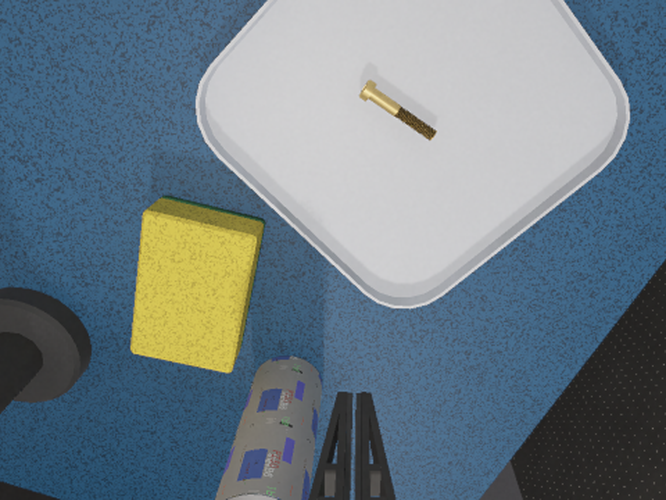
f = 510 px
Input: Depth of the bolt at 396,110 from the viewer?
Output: 306 mm.
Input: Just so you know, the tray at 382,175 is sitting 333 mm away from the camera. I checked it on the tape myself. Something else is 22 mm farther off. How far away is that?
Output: 355 mm.
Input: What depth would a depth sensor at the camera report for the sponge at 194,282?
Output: 339 mm.
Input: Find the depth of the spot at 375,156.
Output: 328 mm.
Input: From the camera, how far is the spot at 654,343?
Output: 608 mm.
